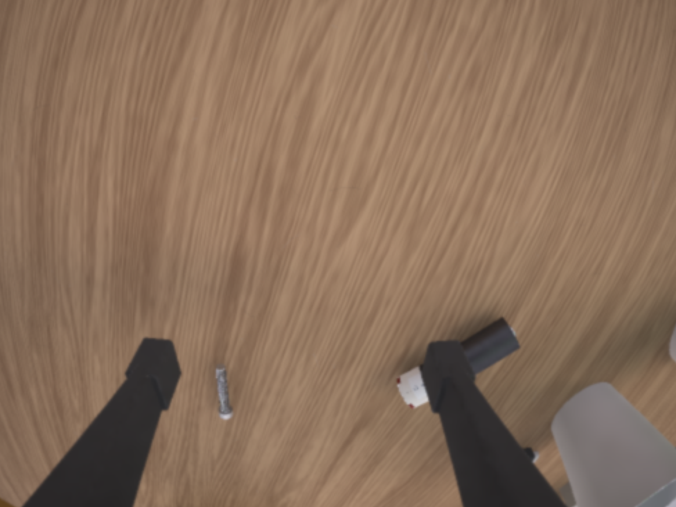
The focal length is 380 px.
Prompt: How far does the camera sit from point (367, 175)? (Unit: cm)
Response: 17 centimeters

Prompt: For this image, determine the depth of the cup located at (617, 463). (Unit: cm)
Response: 17 centimeters

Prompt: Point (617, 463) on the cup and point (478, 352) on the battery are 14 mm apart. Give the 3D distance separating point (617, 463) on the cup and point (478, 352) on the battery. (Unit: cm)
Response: I think there's been a mix-up: it looks like 14 centimeters, not 14 mm.

